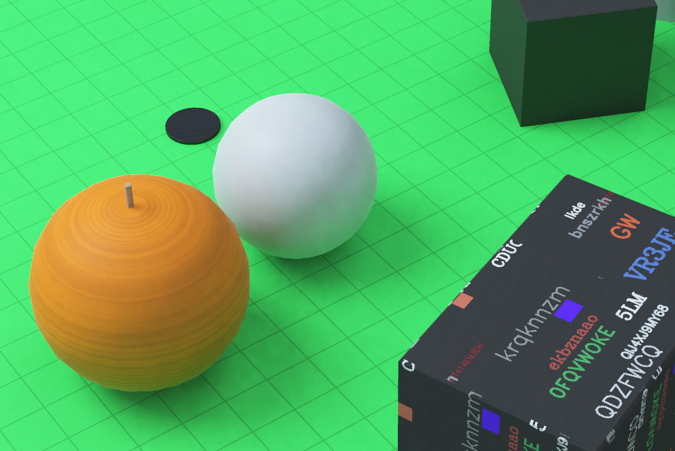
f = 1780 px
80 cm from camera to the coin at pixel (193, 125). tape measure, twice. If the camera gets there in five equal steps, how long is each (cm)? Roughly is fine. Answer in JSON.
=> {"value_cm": 16}
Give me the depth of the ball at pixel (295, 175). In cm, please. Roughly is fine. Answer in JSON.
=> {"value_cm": 69}
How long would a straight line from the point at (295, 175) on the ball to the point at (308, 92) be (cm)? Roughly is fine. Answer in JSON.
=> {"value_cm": 14}
